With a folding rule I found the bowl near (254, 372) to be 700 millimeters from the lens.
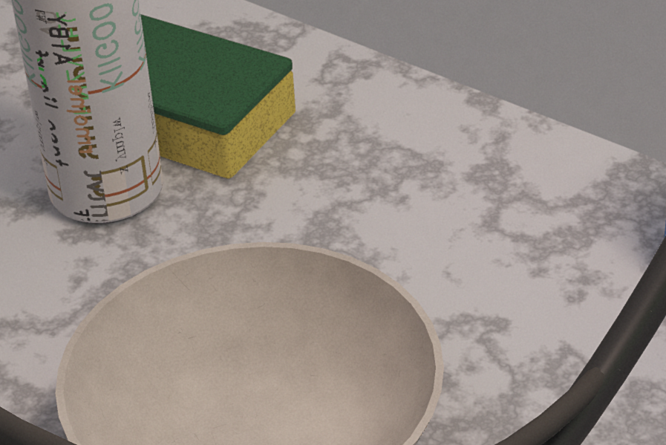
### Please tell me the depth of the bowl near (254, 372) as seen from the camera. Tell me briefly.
I'll go with the given 700 millimeters.

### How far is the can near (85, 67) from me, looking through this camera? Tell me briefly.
It's 725 millimeters away.

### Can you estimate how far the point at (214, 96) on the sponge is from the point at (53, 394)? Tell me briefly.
173 millimeters

